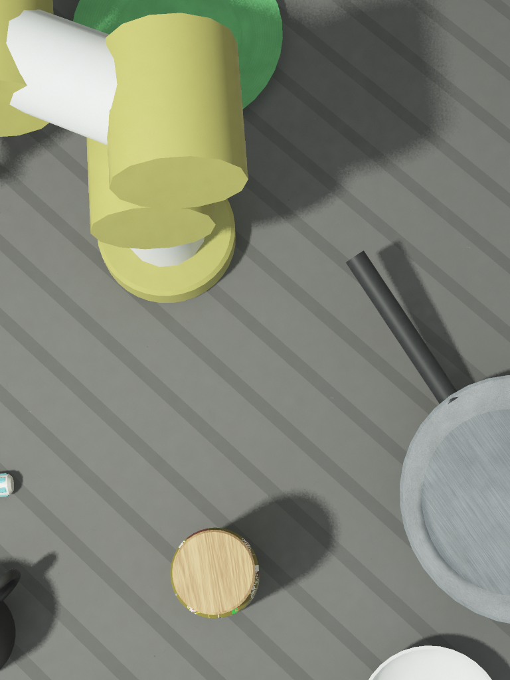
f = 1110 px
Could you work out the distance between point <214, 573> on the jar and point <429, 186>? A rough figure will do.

Estimated: 49 centimeters.

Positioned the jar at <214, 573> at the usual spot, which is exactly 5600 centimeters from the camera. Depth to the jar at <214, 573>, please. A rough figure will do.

5600 centimeters can't be right. It looks like about 96 centimeters.

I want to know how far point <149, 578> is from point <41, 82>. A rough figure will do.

Approximately 49 centimeters.

